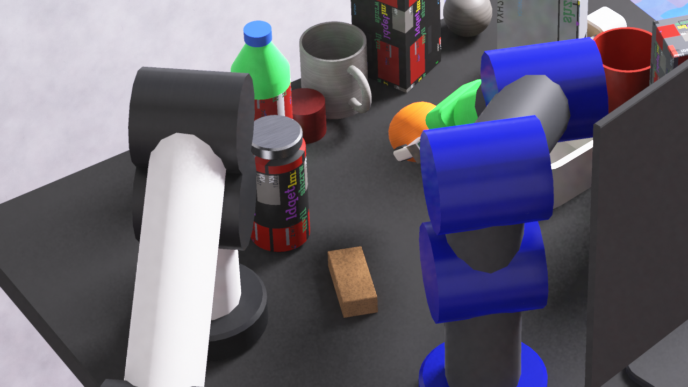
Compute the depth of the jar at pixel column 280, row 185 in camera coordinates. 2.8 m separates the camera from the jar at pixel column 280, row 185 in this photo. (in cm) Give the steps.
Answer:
Depth = 280.0 cm, as given
No estimate is needed, so the answer is 280.0 cm.
